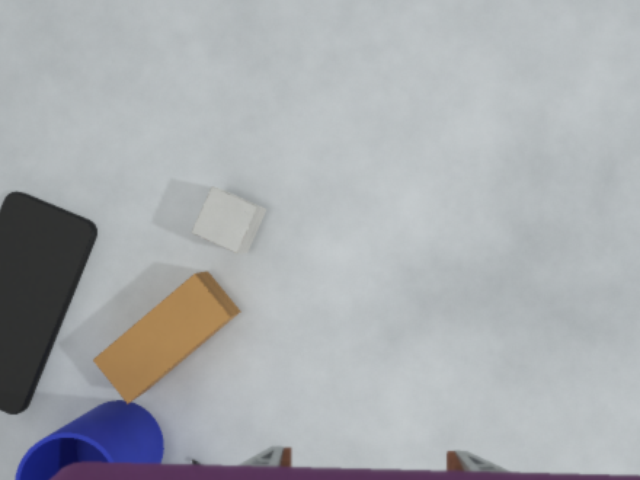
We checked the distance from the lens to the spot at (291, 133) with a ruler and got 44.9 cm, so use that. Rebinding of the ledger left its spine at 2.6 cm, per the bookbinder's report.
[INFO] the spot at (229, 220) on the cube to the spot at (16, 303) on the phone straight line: 17.9 cm.
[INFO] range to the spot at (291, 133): 44.9 cm.
